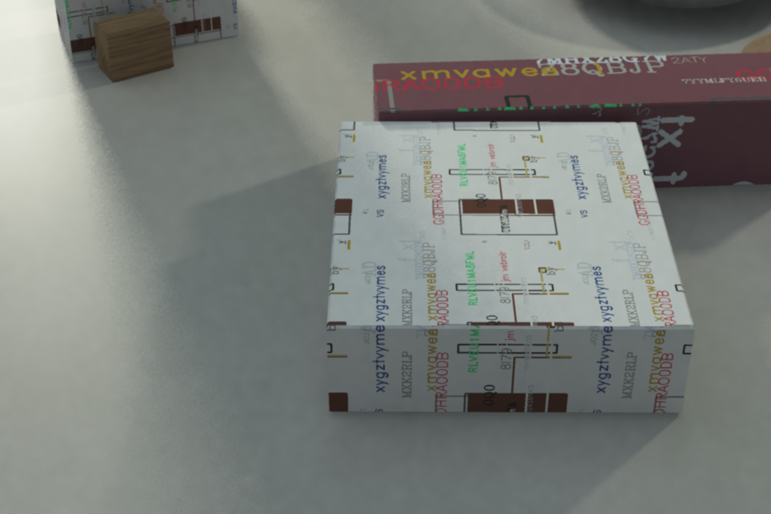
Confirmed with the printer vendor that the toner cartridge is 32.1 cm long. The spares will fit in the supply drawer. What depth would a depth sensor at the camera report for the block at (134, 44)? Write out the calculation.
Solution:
Physical span ≈ 3.8 cm
Opposite edges: (97, 53), (170, 36)
Apparent span = √((170 − 97)² + (53 − 36)²) = 75 px
Focal length ≈ 1400 px
Distance from the camera = focal length × physical span / apparent span = 1400 × 3.8 / 75 = 70.9 cm
